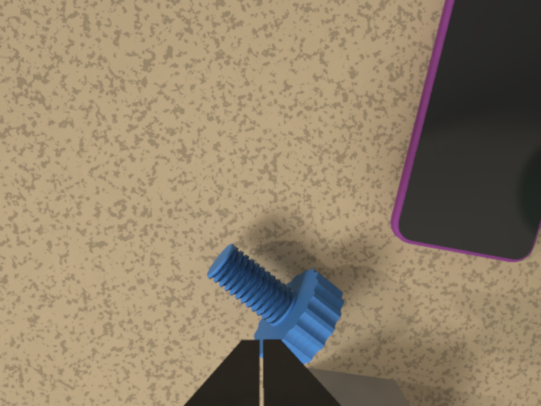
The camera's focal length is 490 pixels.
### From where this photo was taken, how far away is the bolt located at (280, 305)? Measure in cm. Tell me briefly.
Depth: 22.3 cm.

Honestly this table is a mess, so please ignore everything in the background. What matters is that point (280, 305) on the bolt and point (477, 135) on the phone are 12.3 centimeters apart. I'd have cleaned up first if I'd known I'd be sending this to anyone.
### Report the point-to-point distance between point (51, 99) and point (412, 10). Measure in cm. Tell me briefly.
I get 17.2 cm.

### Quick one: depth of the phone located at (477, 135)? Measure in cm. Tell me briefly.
23.1 cm from the camera.

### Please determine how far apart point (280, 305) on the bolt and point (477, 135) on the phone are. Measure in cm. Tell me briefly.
The answer is 12.3 cm.

